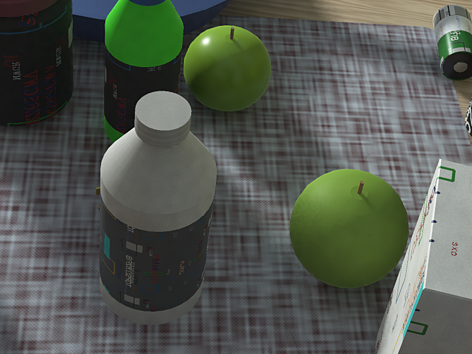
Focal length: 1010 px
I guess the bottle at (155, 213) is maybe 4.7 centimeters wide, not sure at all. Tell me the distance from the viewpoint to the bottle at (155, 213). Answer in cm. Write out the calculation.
Real span ≈ 6.3 cm
Edges: (100, 201), (211, 214)
Apparent span = √((211 - 100)² + (214 - 201)²) = 112 px
Distance from the camera = focal length × real span / apparent span = 1010 × 6.3 / 112 = 56.8 cm
